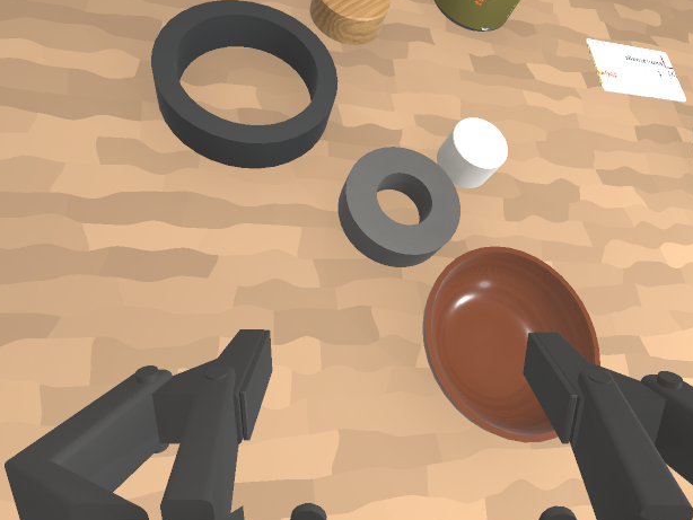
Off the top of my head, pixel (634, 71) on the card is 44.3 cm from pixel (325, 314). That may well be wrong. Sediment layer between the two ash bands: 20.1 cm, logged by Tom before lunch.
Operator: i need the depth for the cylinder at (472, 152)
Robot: 26.8 cm
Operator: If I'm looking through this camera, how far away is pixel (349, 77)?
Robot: 29.8 cm
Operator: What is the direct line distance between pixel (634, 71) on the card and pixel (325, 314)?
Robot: 33.8 cm
